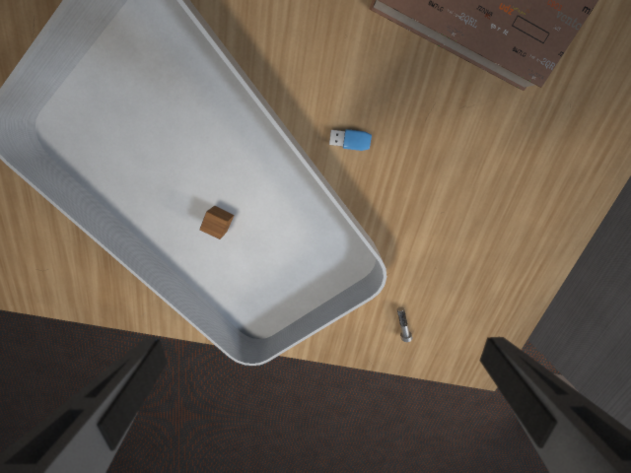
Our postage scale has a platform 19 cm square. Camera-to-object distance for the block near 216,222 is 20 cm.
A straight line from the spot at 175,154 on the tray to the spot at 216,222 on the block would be 6 cm long.
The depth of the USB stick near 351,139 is 19 cm.
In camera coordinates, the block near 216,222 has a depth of 20 cm.
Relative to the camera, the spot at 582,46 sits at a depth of 17 cm.
